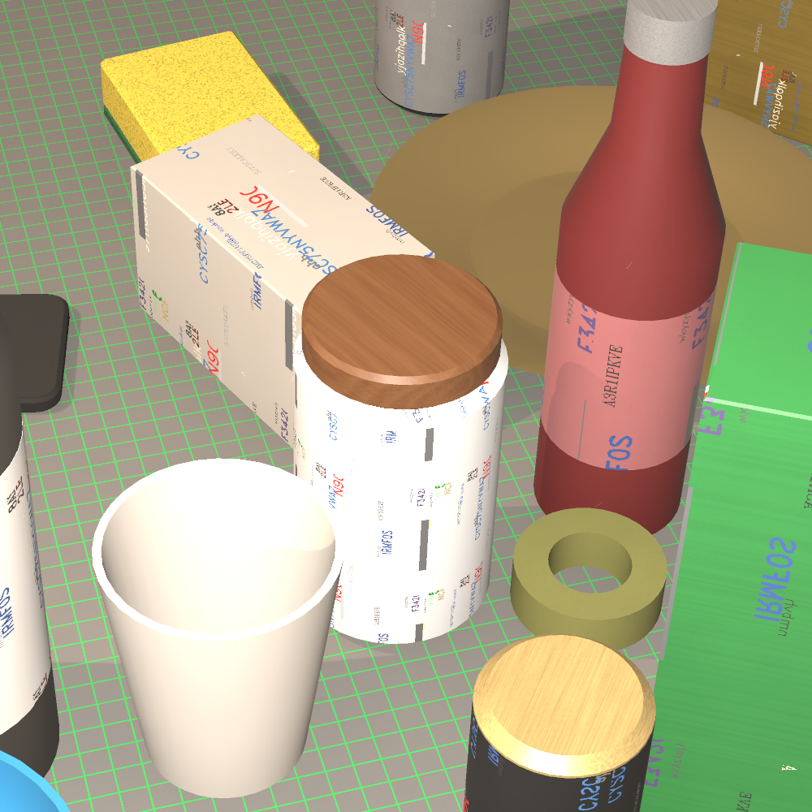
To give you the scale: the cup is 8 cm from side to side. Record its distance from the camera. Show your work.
Real size = 8.0 cm (as stated)
Opposite edges: (119, 656), (335, 594)
Size in pixels = √((335 - 119)² + (656 - 594)²) = 225 px
Focal length ≈ 2130 px
Depth = focal length × real size / size in pixels = 2130 × 8.0 / 225 = 75.7 cm
